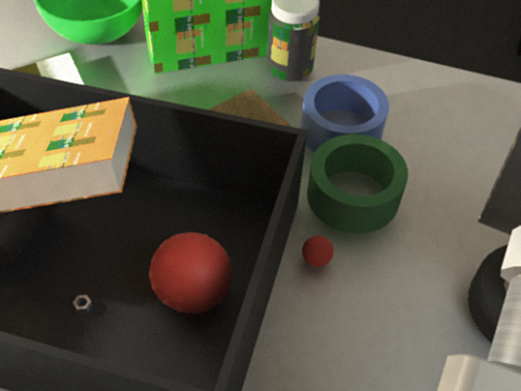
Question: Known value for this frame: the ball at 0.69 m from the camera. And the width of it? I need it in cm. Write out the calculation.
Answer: Distance = 69.0 cm (as stated)
Opposite edges: (302, 251), (333, 251)
Size in the image = 333 − 302 = 31 px
Focal length ≈ 680 px
True size = distance × size in the image ÷ focal length = 69.0 × 31 ÷ 680 = 3.1 cm
